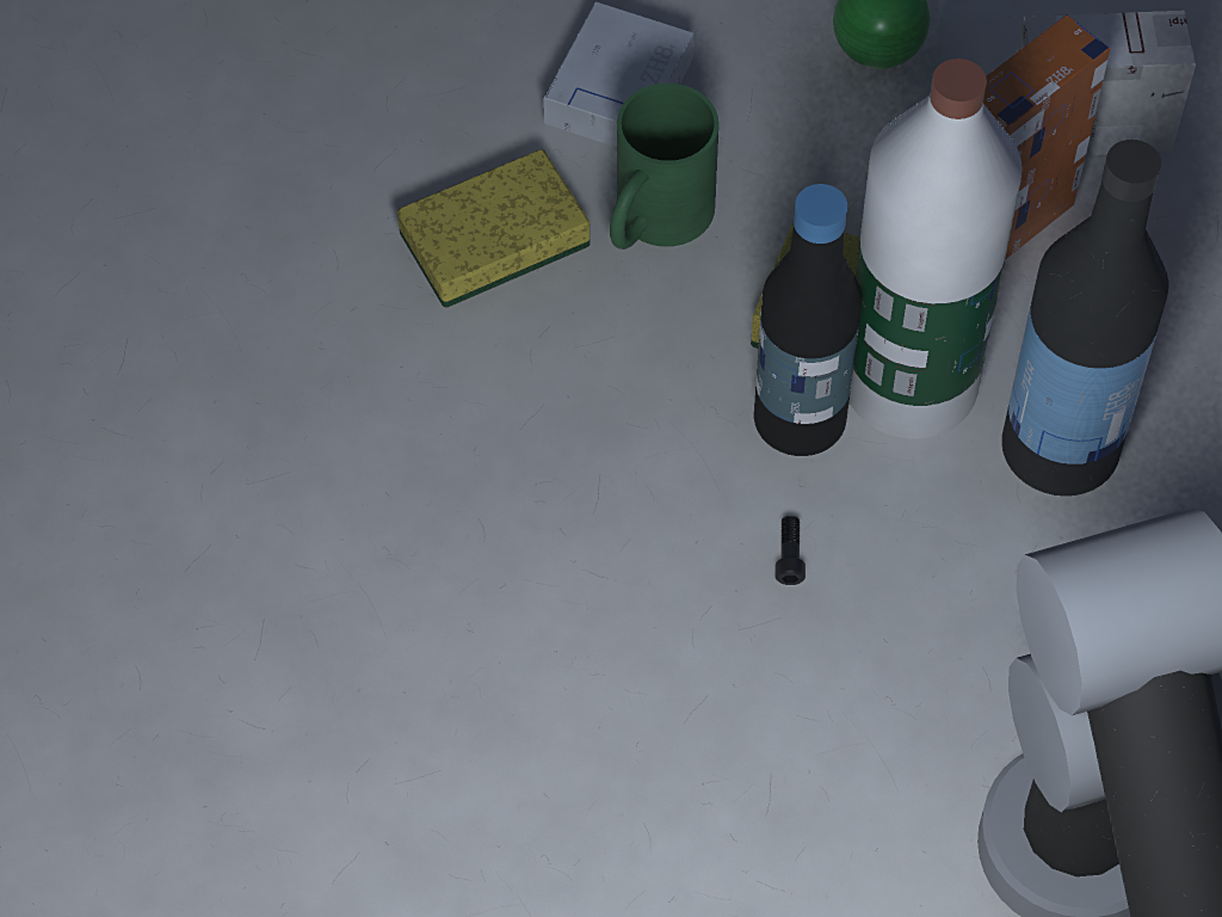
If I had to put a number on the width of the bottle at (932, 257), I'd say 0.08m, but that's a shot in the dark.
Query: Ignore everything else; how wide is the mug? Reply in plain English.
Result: For the mug, the width is 0.06m.
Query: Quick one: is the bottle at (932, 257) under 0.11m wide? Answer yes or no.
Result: Yes.
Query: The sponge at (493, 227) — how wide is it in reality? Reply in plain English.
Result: The physical width of the sponge at (493, 227) comes out to 0.08m.
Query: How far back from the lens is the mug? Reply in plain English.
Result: The camera depth at the mug is 1.81m.
